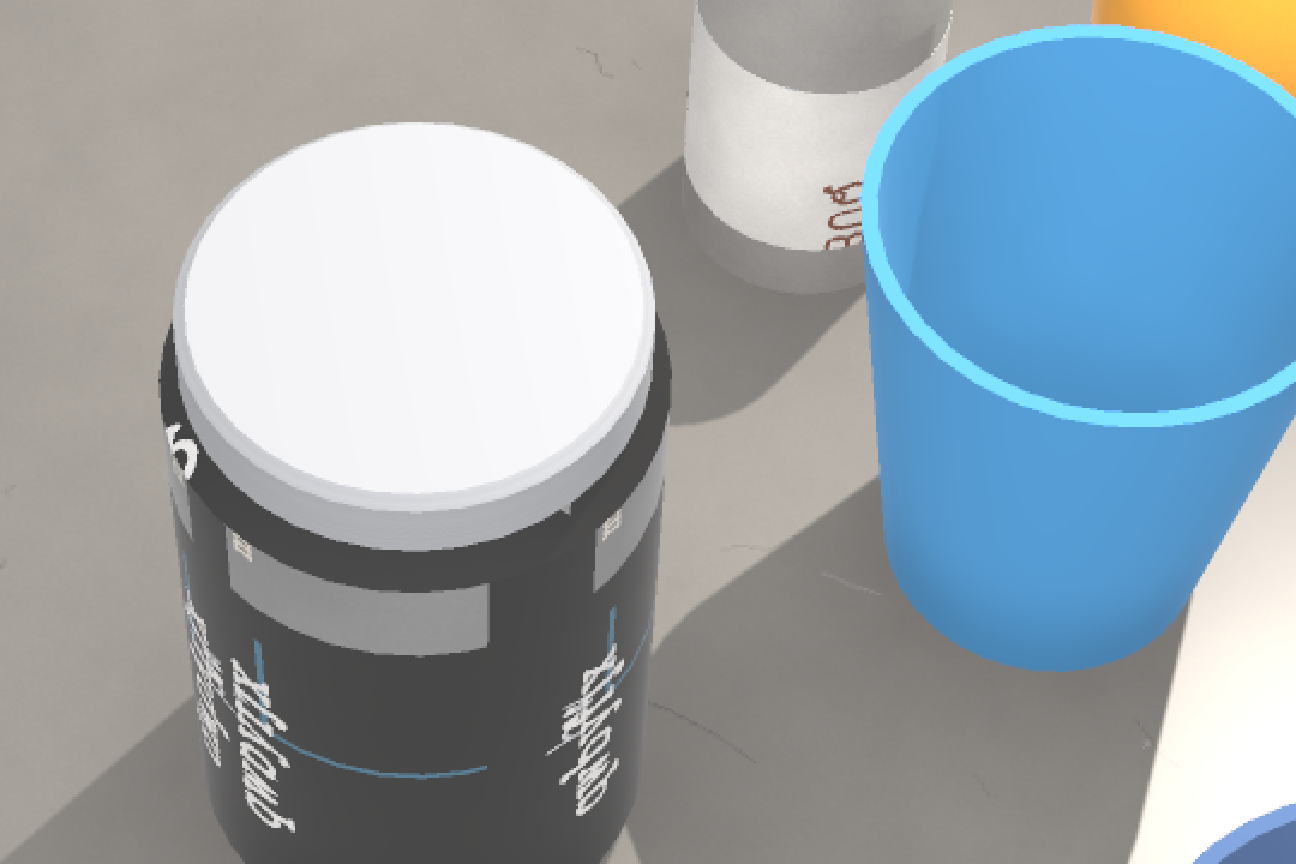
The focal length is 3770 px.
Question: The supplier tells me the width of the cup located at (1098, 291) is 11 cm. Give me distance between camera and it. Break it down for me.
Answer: True span = 11.0 cm, as given
Opposite edges: (861, 214), (1270, 452)
Span in the image = sqrt((1270 - 861)^2 + (452 - 214)^2) = 473 px
Depth = focal length * true span / span in the image = 3770 * 11.0 / 473 = 87.7 cm
